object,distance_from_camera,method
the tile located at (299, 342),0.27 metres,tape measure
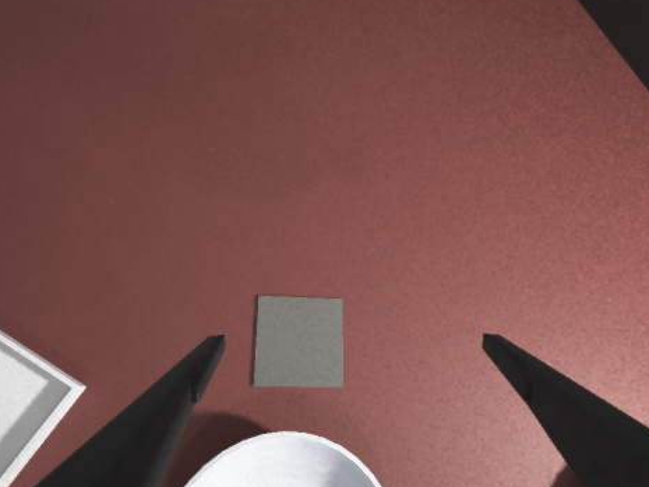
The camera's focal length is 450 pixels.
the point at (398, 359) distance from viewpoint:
0.28 metres
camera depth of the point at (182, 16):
0.33 metres
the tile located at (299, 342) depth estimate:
0.27 metres
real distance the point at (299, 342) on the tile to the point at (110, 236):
0.13 metres
